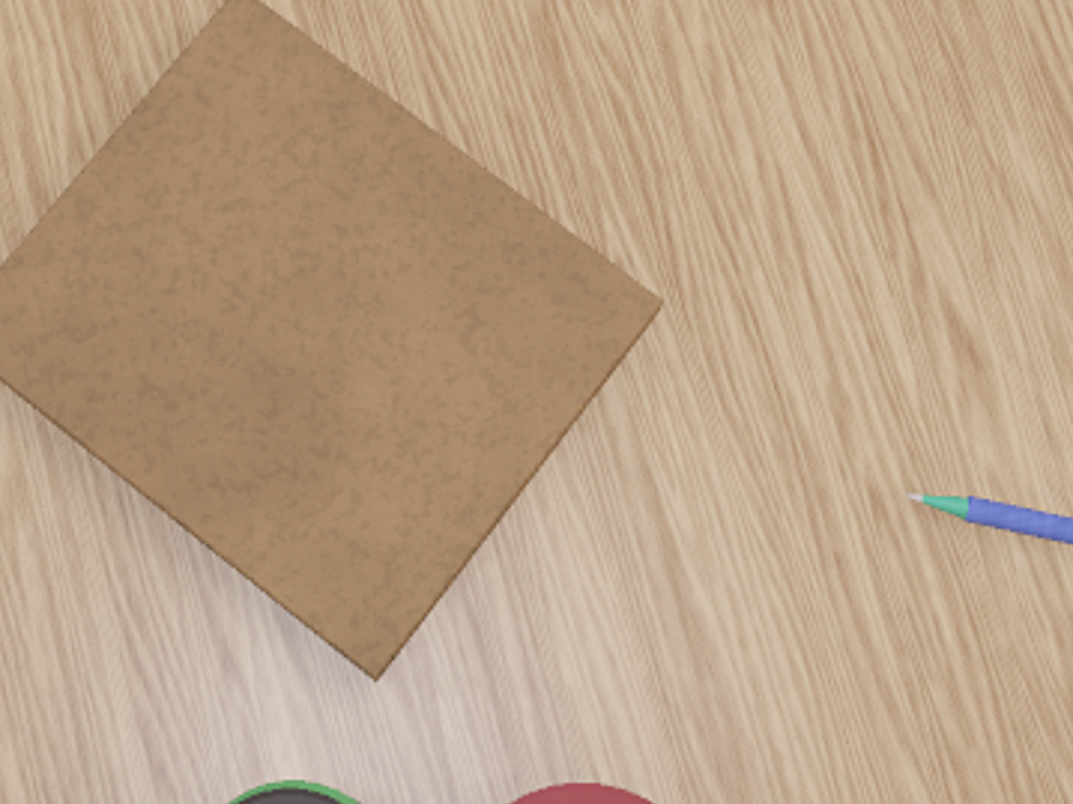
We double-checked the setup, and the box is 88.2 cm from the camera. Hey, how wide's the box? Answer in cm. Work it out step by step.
Depth = 88.2 cm, as given
Edges: (96, 153), (521, 493)
Span in the image = sqrt((521 - 96)^2 + (493 - 153)^2) = 544 px
Focal length: about 2440 px
Real span = depth * span in the image / focal length = 88.2 * 544 / 2440 = 19.7 cm
